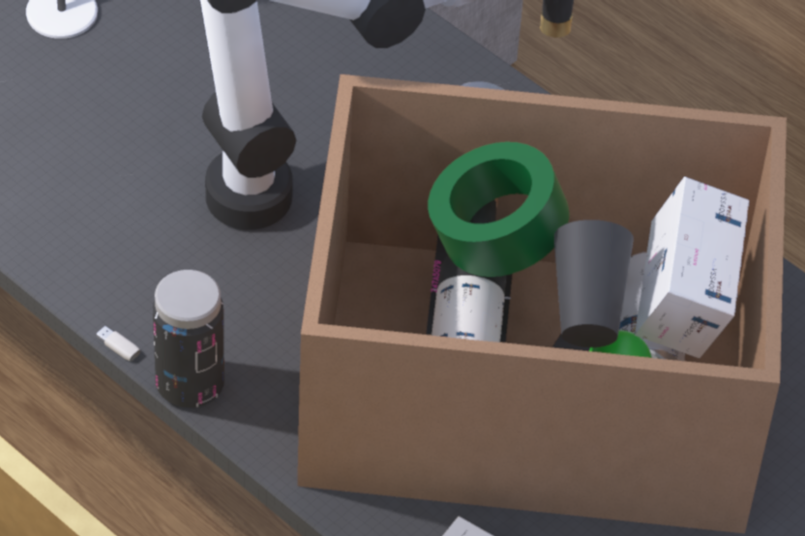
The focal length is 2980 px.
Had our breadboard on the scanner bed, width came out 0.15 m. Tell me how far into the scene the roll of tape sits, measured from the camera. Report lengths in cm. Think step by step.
Actual size ≈ 11.3 cm
Edge pixels: (440, 237), (557, 181)
Apparent size = √((557 − 440)² + (237 − 181)²) = 130 px
Depth = focal length × actual size ÷ apparent size = 2980 × 11.3 ÷ 130 = 259.0 cm
